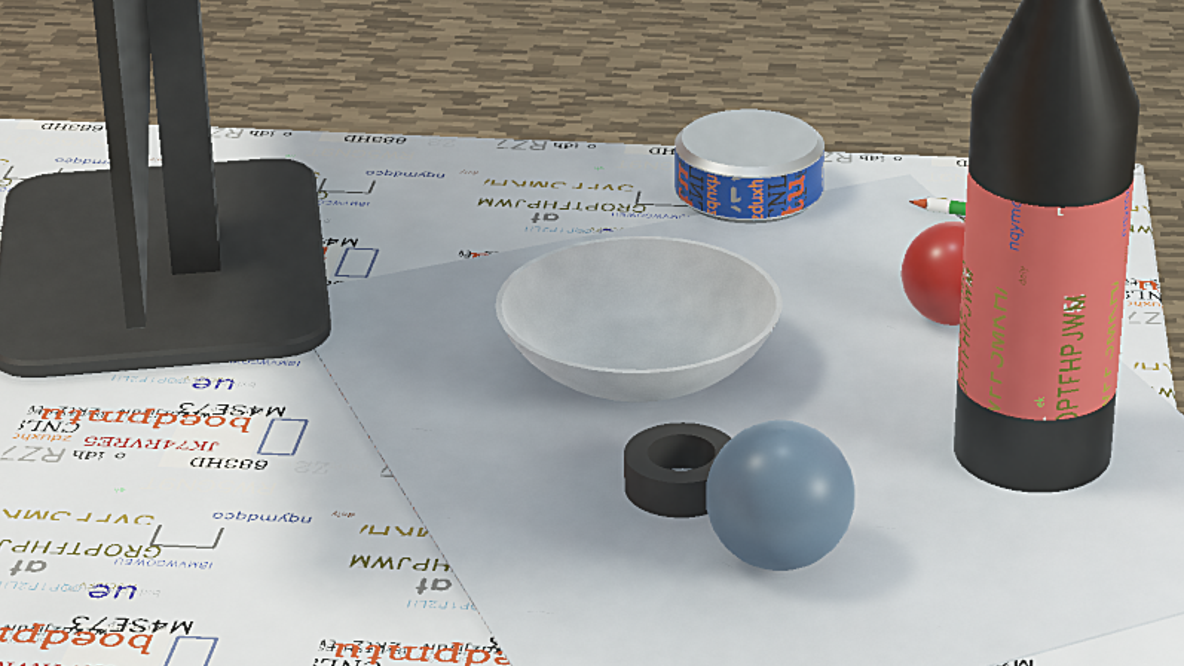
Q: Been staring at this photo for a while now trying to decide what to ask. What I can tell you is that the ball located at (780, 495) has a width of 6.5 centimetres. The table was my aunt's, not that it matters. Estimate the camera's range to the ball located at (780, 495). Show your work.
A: True size = 6.5 cm (your figure)
Opposite edges: (706, 495), (854, 495)
Size in pixels = 854 − 706 = 148 px
Focal length ≈ 2740 px
Distance = focal length × true size / size in pixels = 2740 × 6.5 / 148 = 120.3 cm
